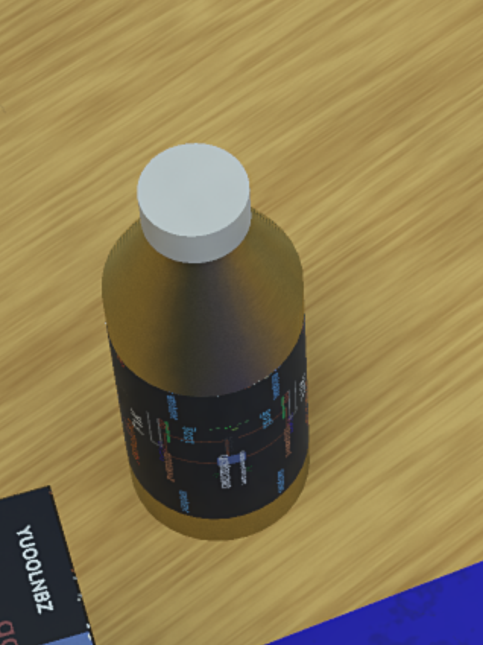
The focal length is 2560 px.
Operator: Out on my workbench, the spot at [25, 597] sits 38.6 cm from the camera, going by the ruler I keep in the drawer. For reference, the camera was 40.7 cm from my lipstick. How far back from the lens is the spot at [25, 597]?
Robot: That's 38.6 cm.
